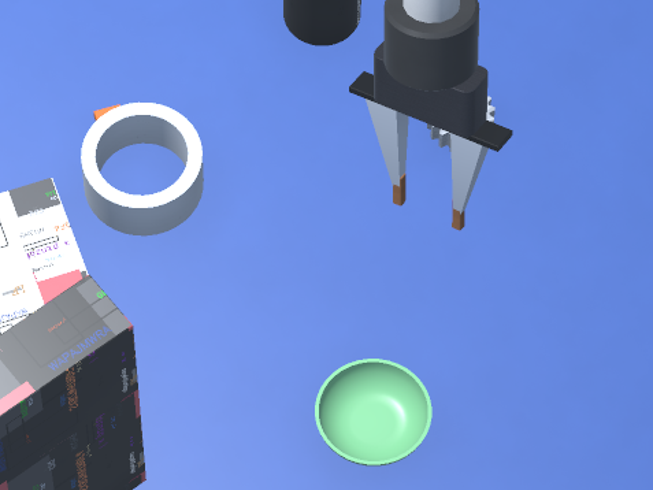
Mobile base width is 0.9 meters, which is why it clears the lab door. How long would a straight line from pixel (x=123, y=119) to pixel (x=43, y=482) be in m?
0.4 meters
